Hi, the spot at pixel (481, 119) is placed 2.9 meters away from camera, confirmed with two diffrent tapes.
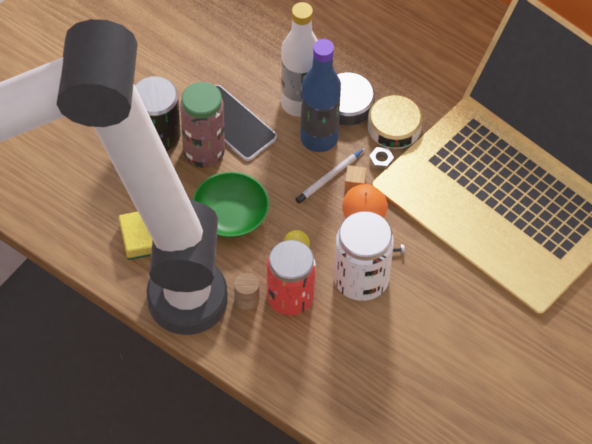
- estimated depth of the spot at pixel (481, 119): 2.9 meters
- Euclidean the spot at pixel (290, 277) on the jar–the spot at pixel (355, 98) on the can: 0.39 meters
